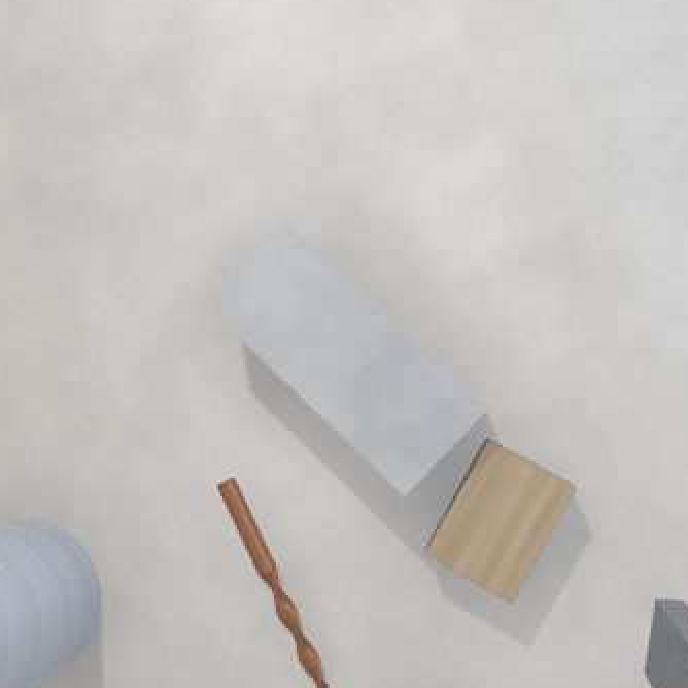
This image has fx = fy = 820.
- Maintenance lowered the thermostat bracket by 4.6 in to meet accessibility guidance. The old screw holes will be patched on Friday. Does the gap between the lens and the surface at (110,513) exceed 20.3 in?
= no
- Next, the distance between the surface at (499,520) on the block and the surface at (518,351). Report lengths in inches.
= 2.7
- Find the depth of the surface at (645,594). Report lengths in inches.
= 12.5
